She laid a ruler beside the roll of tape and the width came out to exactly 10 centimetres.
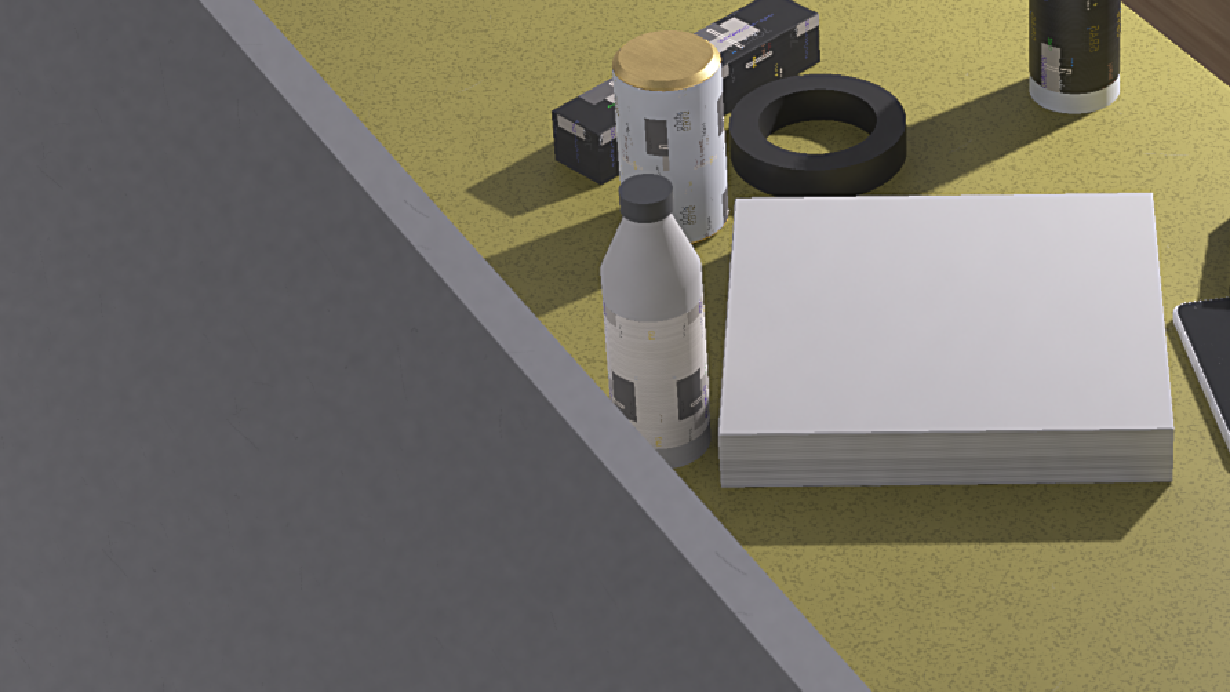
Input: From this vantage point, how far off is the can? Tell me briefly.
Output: Depth: 209 centimetres.
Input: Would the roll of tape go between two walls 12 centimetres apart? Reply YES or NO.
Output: YES.
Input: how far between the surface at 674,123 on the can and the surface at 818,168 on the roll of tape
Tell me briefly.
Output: 11 centimetres
